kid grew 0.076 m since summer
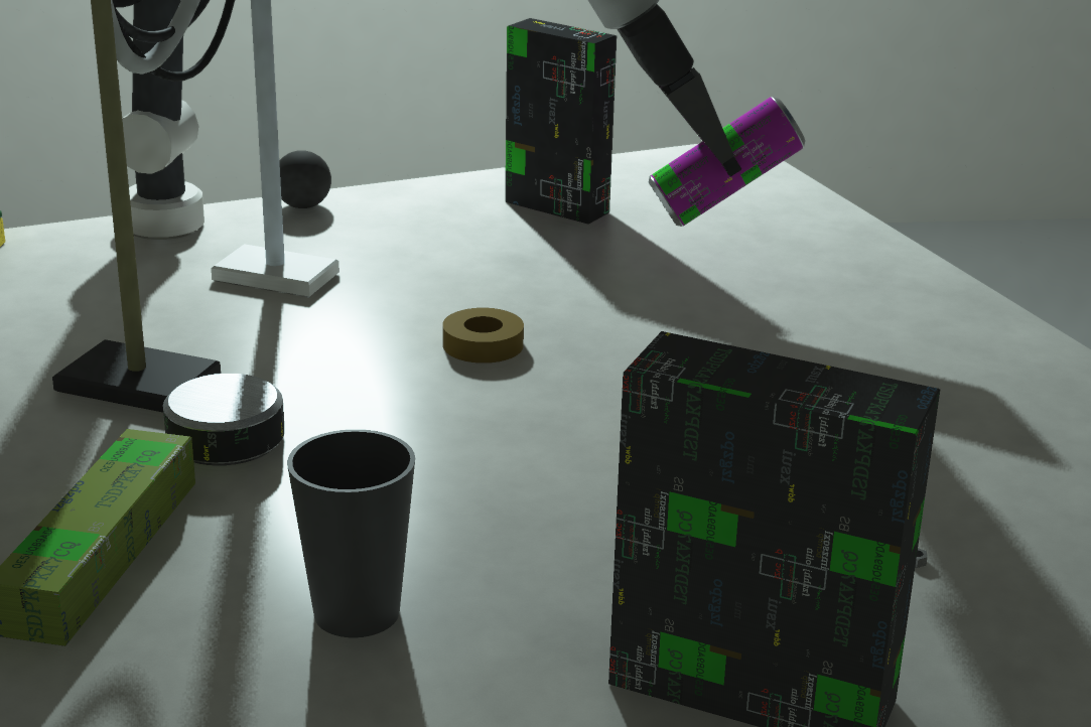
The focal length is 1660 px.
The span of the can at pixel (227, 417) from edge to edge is 0.083 m.
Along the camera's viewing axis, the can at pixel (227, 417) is 1.175 m out.
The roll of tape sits 1.348 m from the camera.
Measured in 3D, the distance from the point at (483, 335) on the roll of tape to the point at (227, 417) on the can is 0.249 m.
